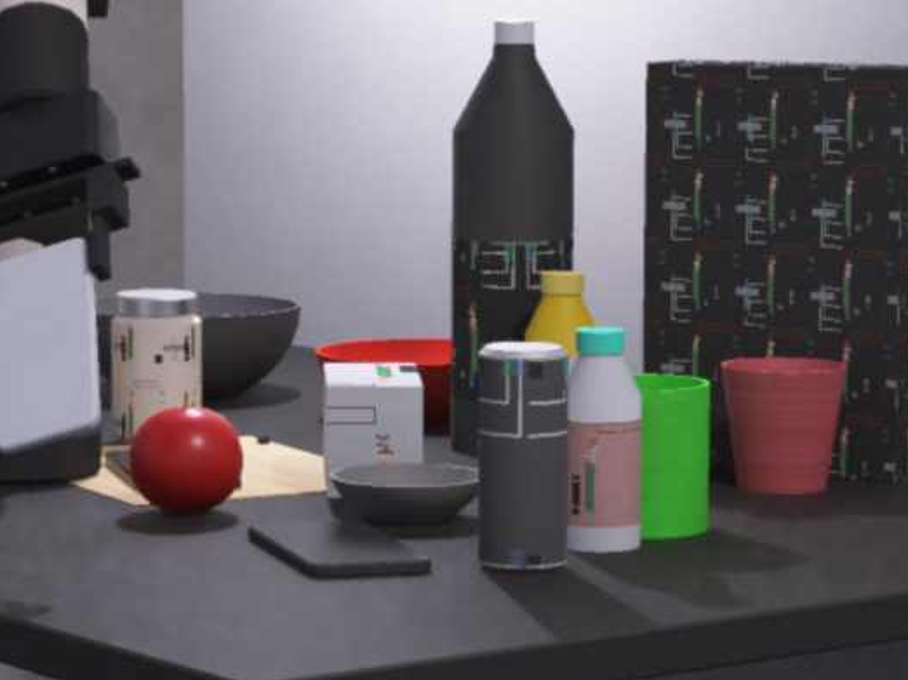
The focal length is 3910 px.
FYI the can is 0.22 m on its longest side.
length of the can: 0.22 m
